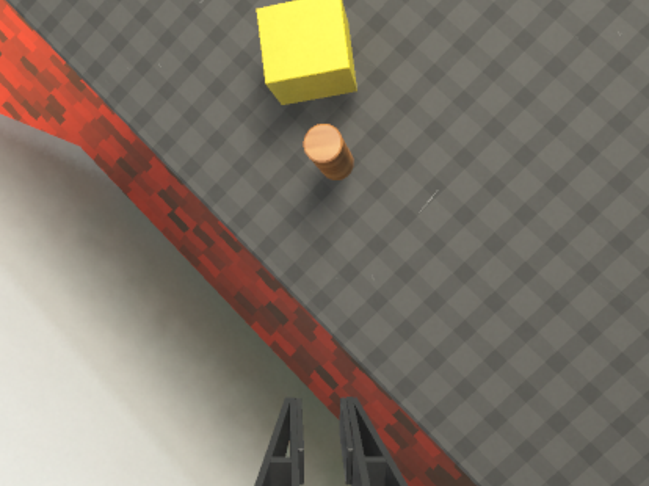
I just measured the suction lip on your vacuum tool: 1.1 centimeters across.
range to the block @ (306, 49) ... 33.6 centimeters
